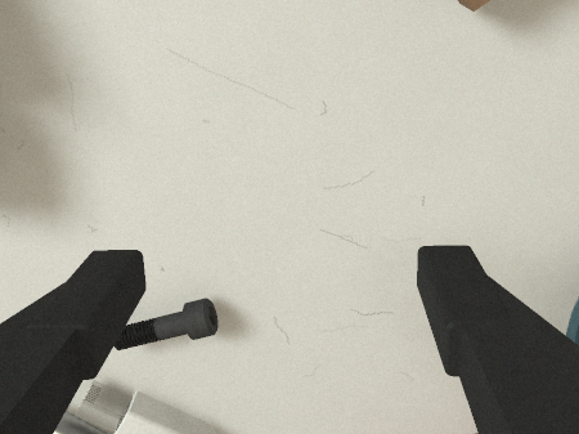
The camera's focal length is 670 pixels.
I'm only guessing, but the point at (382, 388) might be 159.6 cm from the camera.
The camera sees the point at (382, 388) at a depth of 23.9 cm.
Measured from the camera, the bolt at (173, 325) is 22.1 cm away.
